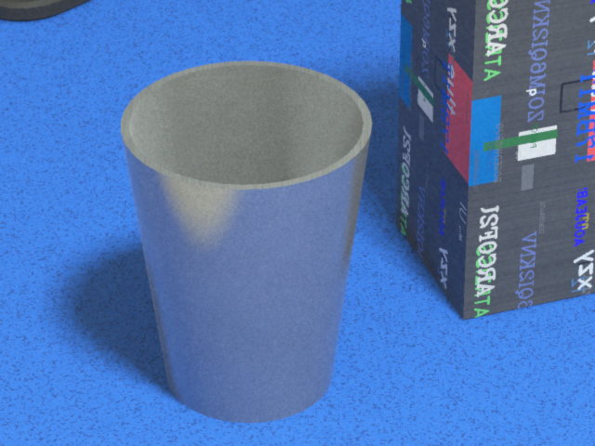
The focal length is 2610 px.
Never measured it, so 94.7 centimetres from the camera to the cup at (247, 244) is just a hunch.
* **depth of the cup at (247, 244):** 87.8 centimetres
